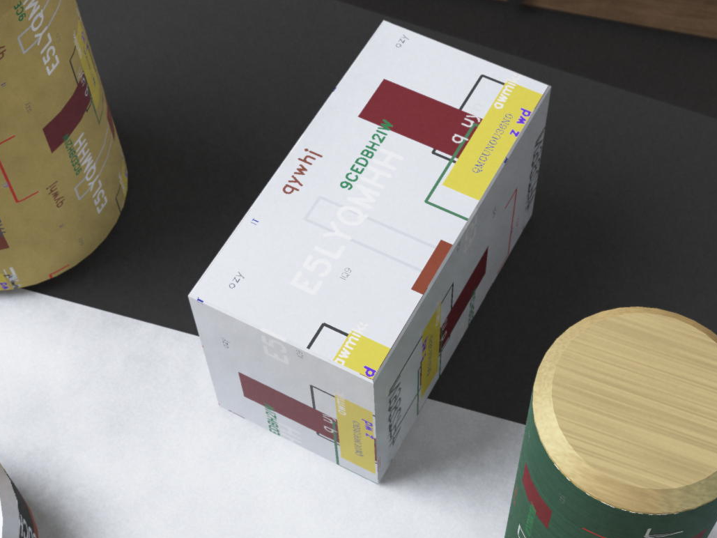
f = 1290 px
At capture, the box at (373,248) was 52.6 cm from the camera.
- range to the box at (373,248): 52.6 cm
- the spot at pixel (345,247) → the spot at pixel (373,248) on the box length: 1.1 cm
